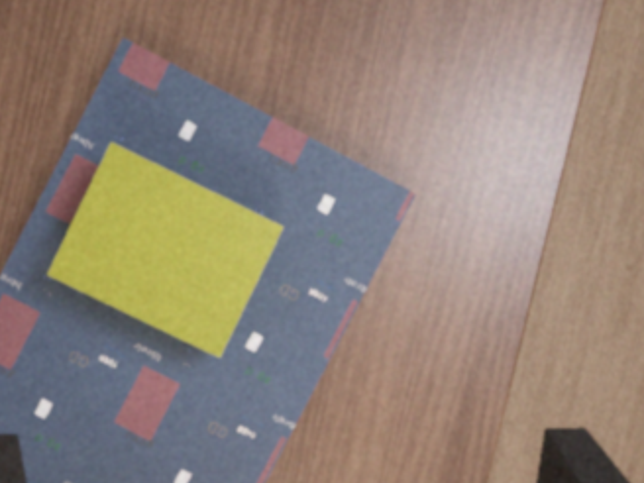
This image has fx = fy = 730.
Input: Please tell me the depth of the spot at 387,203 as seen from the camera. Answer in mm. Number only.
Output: 299
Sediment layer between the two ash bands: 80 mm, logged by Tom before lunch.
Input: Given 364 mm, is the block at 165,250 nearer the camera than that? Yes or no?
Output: yes
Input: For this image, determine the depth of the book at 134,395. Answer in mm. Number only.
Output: 283
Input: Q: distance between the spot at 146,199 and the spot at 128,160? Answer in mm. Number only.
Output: 15
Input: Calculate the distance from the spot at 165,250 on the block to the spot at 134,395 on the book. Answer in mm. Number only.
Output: 66
